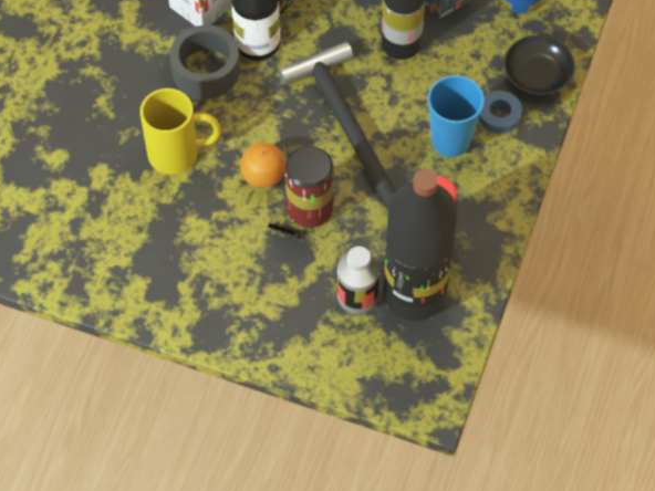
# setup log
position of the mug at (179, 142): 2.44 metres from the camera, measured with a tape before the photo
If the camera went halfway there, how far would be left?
1.22 metres
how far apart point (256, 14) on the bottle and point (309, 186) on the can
around 0.3 metres
